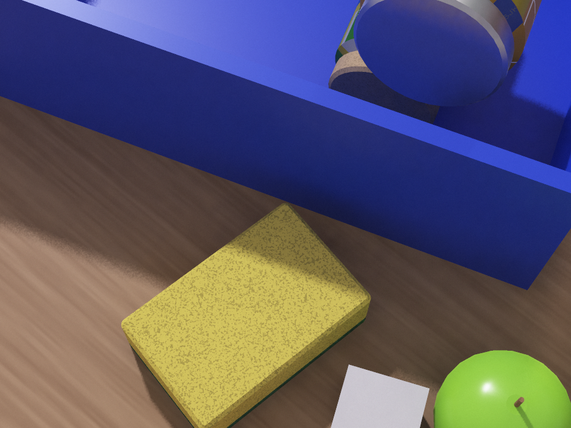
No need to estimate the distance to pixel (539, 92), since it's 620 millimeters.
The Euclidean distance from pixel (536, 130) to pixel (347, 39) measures 134 millimeters.
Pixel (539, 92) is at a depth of 620 millimeters.
